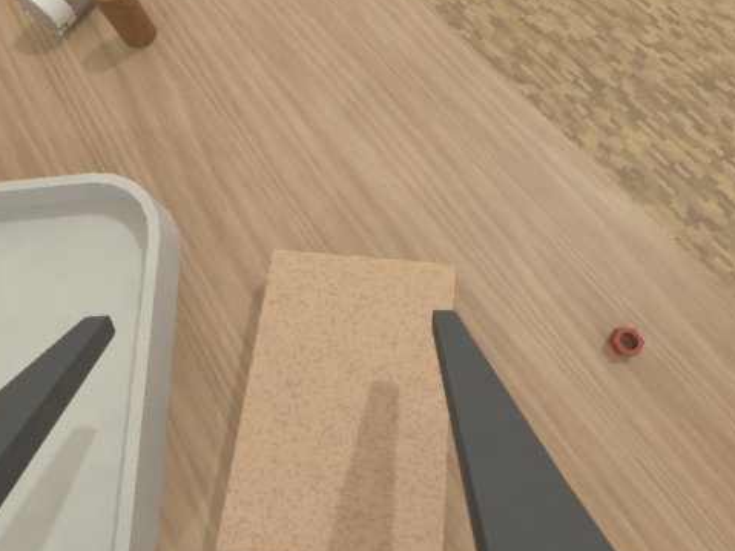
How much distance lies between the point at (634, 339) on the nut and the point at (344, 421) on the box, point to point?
0.112 meters
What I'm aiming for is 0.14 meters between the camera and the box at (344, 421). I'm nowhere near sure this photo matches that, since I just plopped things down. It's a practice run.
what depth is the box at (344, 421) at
0.149 meters
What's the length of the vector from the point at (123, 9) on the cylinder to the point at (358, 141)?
0.133 meters
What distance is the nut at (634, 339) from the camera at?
0.169 meters
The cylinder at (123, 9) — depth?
0.205 meters
